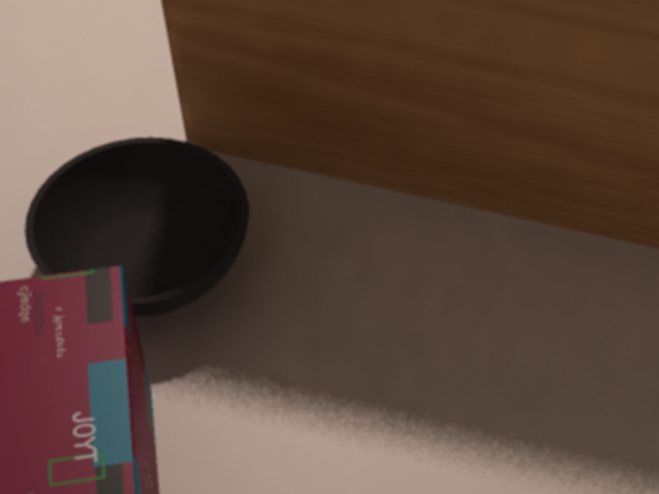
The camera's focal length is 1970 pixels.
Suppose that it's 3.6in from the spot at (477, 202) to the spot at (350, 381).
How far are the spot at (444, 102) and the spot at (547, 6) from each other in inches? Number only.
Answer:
2.6
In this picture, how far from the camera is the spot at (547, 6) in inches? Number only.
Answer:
25.6
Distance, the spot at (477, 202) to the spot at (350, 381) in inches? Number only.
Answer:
3.6
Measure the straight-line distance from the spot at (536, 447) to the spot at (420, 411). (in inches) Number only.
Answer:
1.7
